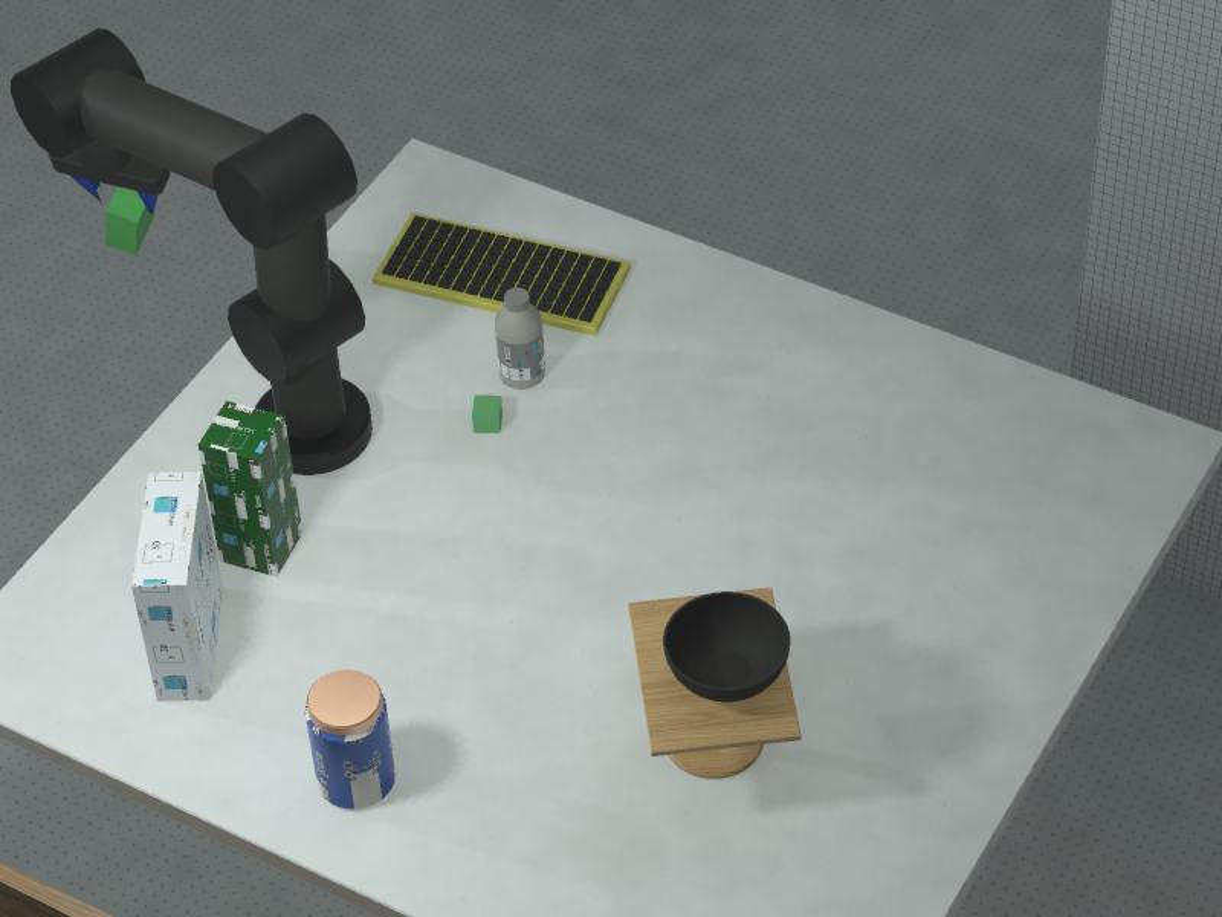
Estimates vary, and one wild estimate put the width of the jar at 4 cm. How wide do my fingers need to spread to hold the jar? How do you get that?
Depth ≈ 325.3 cm
Endpoints: (310, 745), (390, 732)
Size in the image = √((390 - 310)² + (745 - 732)²) = 81 px
Focal length ≈ 3060 px
True size = depth · size in the image / focal length = 325.3 · 81 / 3060 = 8.6 cm
